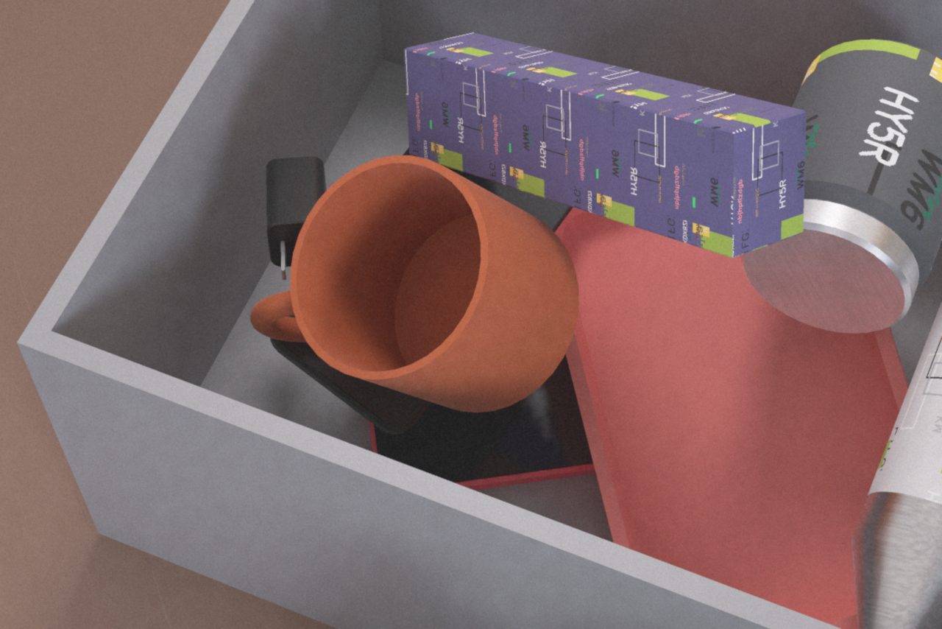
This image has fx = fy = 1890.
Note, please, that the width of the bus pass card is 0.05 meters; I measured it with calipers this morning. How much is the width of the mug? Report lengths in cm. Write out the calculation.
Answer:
Depth ~ 73.8 cm
Edge pixels: (303, 226), (566, 351)
Size in pixels = sqrt((566 - 303)**2 + (351 - 226)**2) = 291 px
True size = depth * size in pixels / focal length = 73.8 * 291 / 1890 = 11.4 cm
